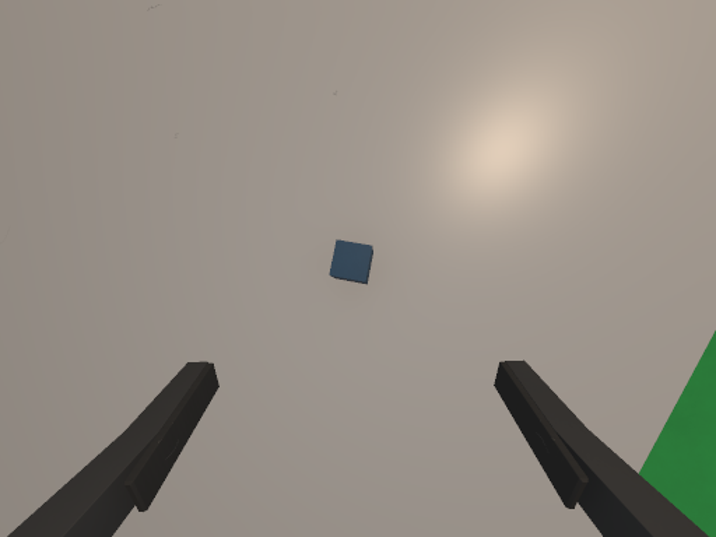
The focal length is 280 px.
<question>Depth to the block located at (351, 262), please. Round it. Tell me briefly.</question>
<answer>Roughly 14 centimetres.</answer>
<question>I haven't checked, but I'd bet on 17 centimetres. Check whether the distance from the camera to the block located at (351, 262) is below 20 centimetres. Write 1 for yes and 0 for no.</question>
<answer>1</answer>
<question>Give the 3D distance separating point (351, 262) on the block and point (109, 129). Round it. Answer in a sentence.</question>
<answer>It comes to 18 centimetres.</answer>
